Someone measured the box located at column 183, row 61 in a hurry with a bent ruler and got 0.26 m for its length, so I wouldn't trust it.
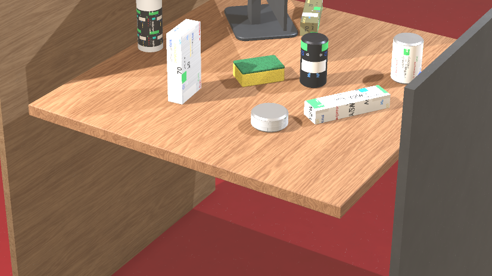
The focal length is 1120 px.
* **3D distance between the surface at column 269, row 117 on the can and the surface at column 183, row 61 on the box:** 0.25 m.
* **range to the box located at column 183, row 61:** 2.58 m.
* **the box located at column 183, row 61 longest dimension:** 0.19 m.
